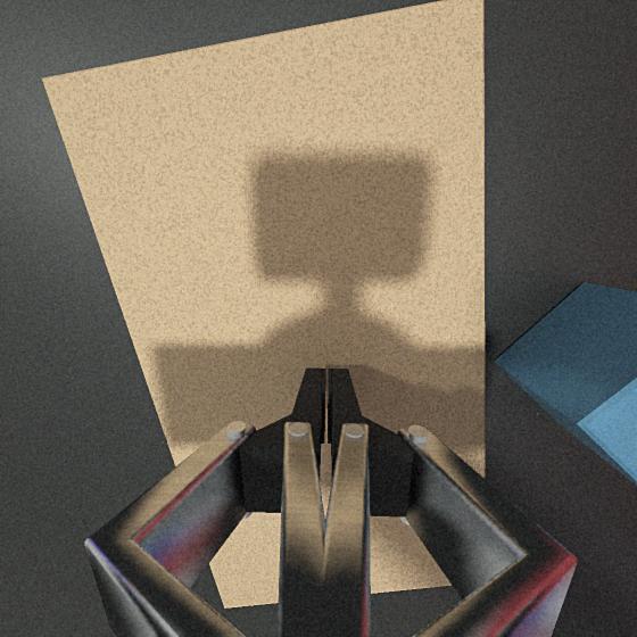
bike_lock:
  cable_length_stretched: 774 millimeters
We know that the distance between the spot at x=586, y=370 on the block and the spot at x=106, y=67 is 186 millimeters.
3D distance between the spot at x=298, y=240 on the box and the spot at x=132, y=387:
112 millimeters
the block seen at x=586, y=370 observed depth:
105 millimeters
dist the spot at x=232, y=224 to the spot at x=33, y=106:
93 millimeters
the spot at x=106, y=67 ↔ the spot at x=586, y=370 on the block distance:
186 millimeters
